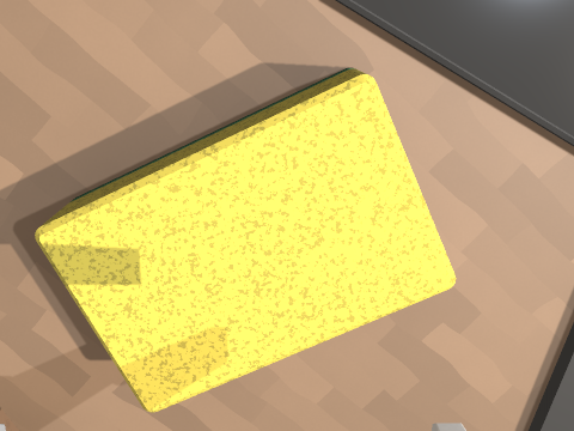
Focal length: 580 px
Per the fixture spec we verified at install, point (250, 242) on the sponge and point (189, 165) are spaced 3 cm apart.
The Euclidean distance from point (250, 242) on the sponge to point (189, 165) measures 3 cm.
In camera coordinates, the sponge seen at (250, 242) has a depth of 18 cm.
